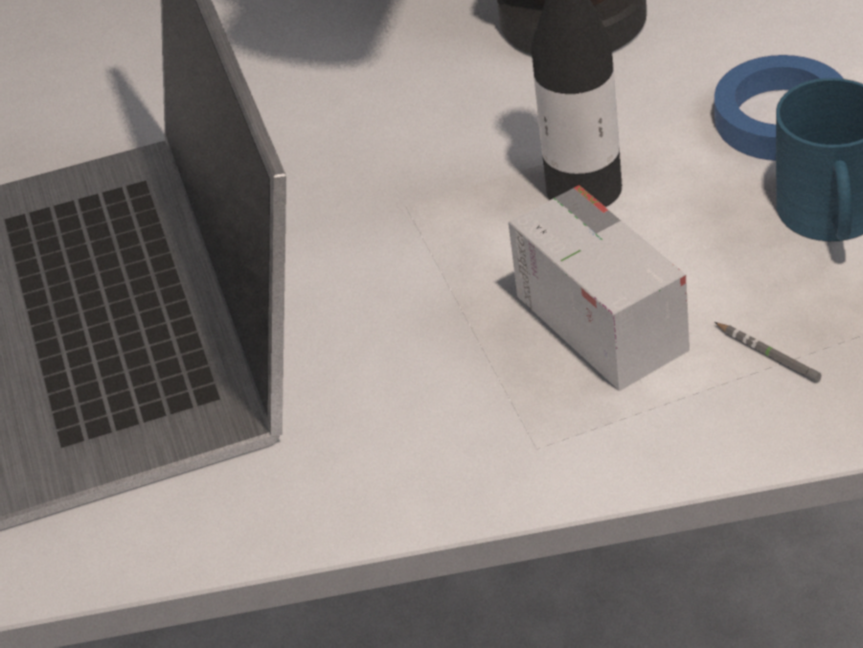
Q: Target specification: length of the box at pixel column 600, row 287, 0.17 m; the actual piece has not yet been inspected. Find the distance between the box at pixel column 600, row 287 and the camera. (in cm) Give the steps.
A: Real span: about 15.0 cm
Opposite edges: (523, 214), (678, 356)
Apparent span = sqrt((678 - 523)^2 + (356 - 214)^2) = 210 px
Focal length: about 1990 px
Distance = focal length * real span / apparent span = 1990 * 15.0 / 210 = 142.1 cm
